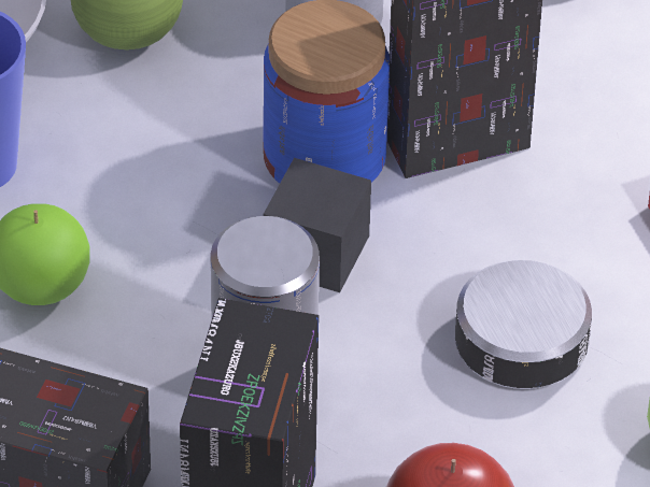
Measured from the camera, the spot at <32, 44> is 8.1ft away.
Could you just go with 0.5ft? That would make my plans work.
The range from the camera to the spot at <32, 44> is 8.1ft.
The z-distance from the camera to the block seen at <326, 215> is 7.5ft.
